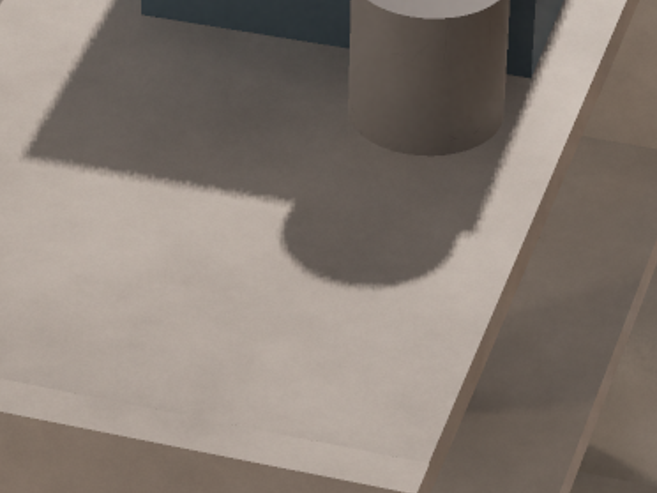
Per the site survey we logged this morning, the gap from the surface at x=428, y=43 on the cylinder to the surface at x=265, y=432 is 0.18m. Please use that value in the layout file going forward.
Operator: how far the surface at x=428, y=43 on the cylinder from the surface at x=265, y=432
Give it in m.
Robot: 0.18m
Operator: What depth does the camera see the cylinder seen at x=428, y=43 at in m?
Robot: 1.49m.
